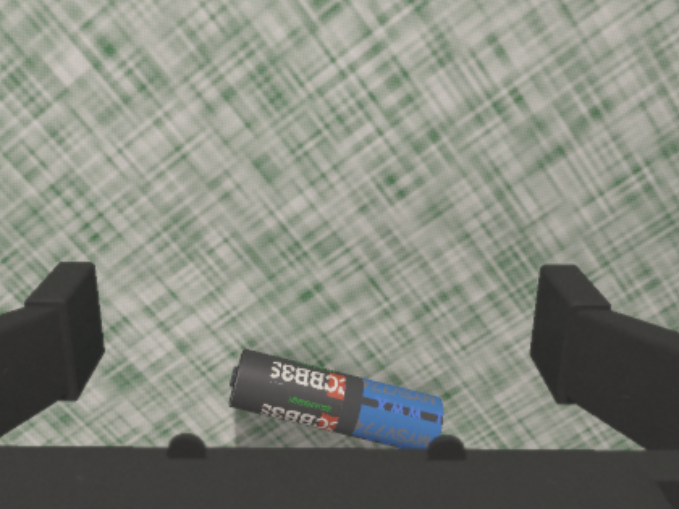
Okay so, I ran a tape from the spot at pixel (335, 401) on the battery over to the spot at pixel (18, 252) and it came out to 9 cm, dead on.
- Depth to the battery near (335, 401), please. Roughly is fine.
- about 17 cm
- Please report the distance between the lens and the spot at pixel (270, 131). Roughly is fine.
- about 16 cm
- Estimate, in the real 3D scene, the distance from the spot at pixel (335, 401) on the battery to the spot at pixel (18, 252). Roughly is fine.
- 9 cm
